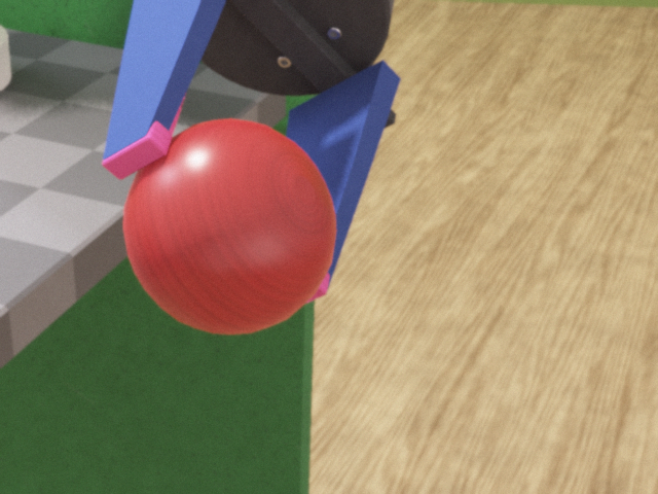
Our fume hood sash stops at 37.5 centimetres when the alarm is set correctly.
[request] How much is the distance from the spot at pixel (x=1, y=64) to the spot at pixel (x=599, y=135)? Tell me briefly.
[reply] It's about 213.5 centimetres.
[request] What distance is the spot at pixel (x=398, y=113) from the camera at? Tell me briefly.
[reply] I'd estimate 283.5 centimetres.
